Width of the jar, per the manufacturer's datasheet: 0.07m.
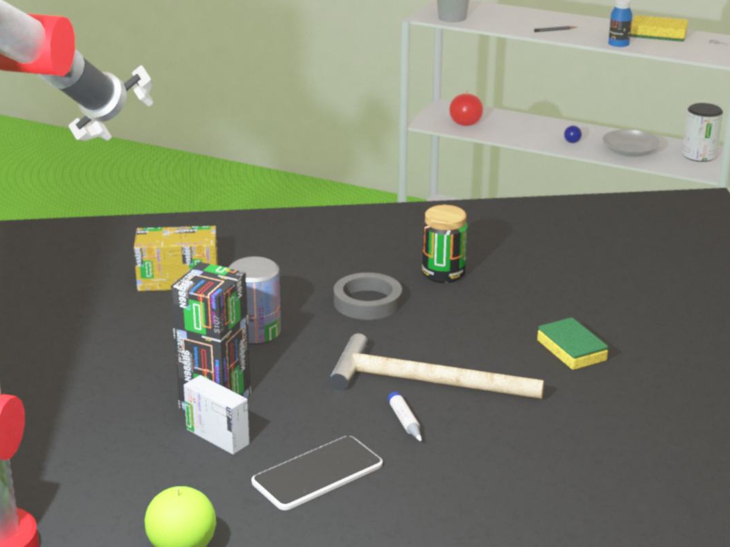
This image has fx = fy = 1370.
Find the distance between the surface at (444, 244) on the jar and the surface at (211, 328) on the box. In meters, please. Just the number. 0.53
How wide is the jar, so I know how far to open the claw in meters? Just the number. 0.07
